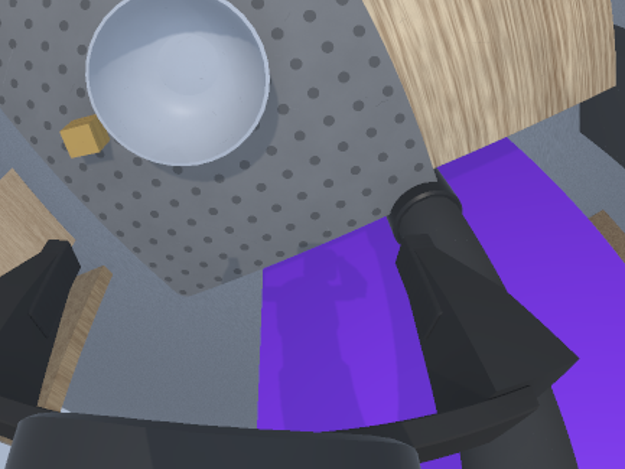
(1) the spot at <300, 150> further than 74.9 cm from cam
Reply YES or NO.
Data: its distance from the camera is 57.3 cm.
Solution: NO.
